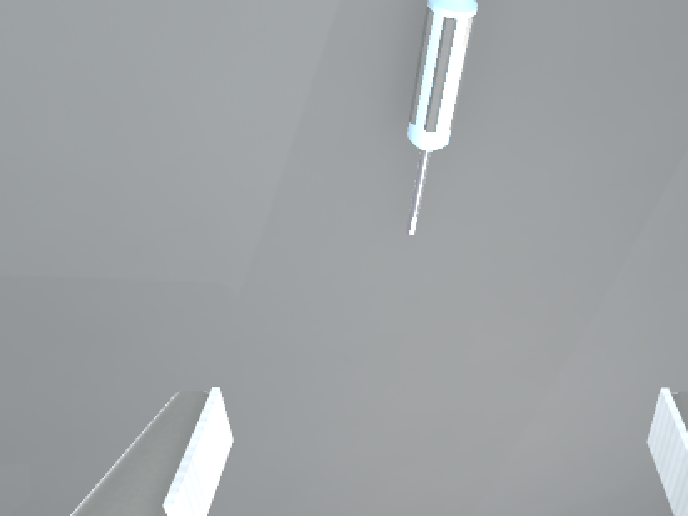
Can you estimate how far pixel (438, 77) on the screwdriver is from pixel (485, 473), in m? 0.35
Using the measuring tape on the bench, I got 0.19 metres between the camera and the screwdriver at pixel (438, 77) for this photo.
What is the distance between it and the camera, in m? 0.19
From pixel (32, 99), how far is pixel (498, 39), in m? 0.14
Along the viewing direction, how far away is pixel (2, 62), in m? 0.18
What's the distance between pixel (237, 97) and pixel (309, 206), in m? 0.05
